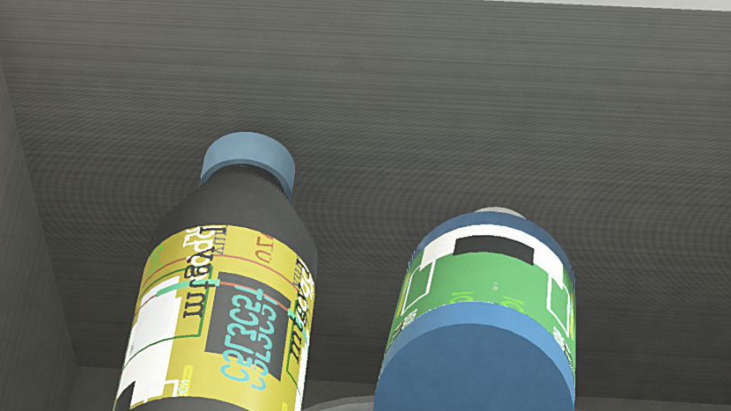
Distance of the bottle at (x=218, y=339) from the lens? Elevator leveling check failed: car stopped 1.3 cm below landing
It's about 46.9 cm away.
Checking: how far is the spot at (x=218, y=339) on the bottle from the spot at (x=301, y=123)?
Looks like 11.8 cm.
